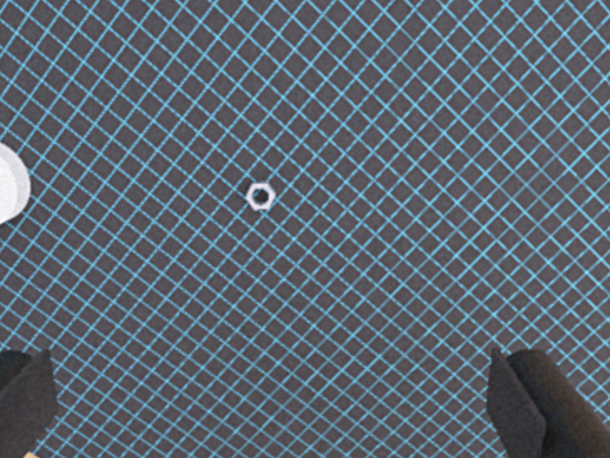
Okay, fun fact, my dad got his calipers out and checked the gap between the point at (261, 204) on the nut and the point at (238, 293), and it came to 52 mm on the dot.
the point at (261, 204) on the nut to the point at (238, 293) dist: 52 mm
